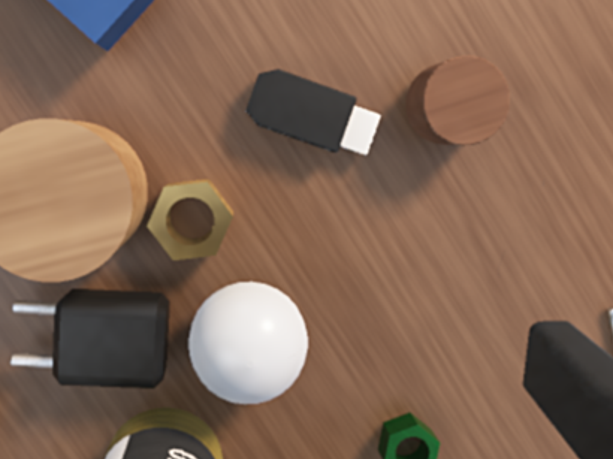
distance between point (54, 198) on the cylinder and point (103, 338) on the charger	5.1 centimeters
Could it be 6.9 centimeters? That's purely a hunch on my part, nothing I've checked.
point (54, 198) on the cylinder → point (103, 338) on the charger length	5.1 centimeters
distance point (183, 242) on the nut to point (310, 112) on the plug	6.3 centimeters
